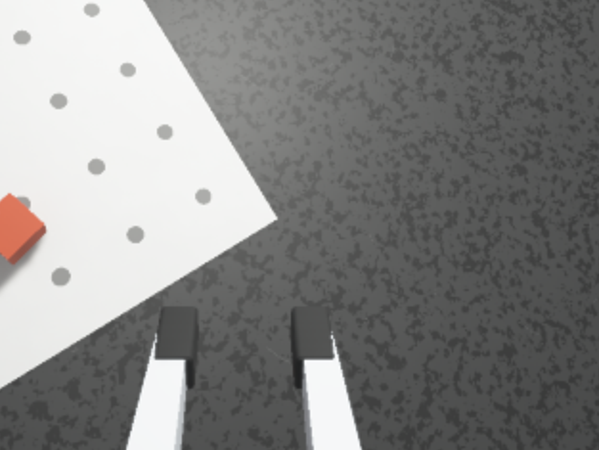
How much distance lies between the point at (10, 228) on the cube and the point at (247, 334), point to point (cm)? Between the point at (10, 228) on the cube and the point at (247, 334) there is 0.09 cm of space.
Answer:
About 15.6 cm, going by the photo. Is 0.09 cm a typo?
